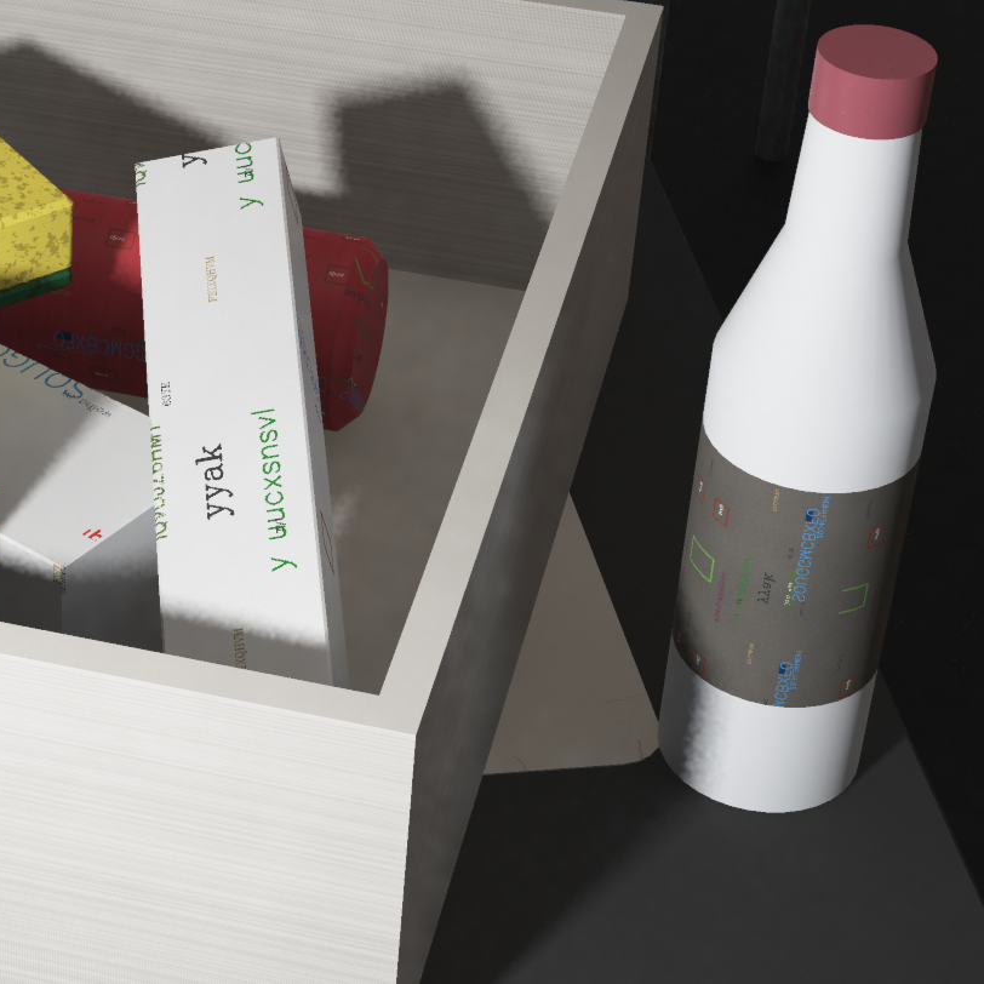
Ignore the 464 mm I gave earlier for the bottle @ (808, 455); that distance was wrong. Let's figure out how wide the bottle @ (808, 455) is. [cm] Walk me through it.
Depth ≈ 75.6 cm
Edge pixels: (705, 396), (923, 439)
Span in pixels = sqrt((923 - 705)^2 + (439 - 396)^2) = 222 px
Focal length ≈ 2800 px
True span = depth * span in pixels / focal length = 75.6 * 222 / 2800 = 6.0 cm
